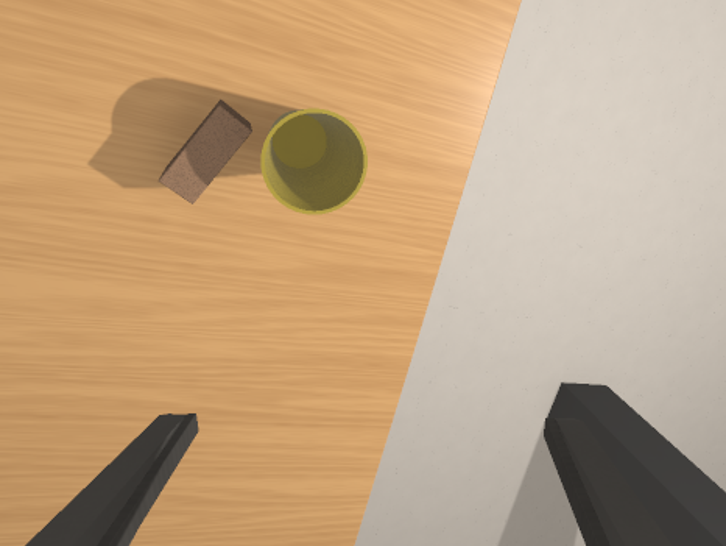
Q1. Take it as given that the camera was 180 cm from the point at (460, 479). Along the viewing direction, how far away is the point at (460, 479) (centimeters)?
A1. That's 180 cm.

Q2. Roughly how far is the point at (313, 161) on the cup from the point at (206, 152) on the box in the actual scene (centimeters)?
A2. I get 10.6 cm.

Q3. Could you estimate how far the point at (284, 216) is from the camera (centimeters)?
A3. Depth: 48.8 cm.

